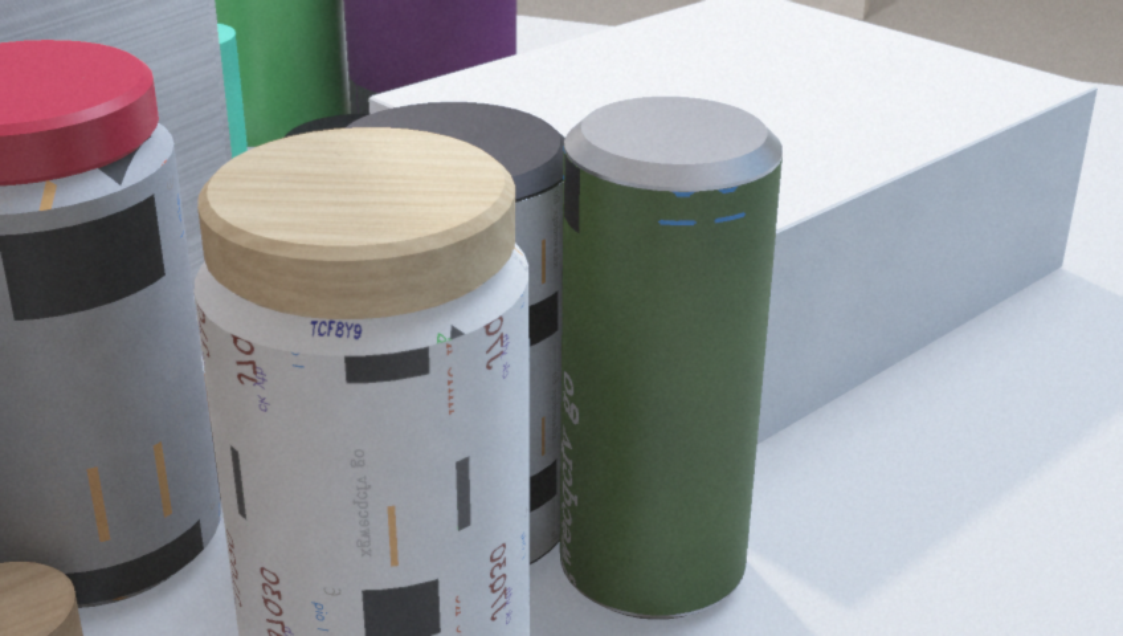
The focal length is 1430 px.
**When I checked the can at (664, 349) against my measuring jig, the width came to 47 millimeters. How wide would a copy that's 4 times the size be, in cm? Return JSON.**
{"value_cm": 18.8}

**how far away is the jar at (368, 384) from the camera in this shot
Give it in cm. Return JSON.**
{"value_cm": 24.4}

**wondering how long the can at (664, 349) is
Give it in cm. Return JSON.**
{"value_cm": 12.8}

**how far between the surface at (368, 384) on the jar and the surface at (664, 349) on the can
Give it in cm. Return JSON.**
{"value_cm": 9.3}

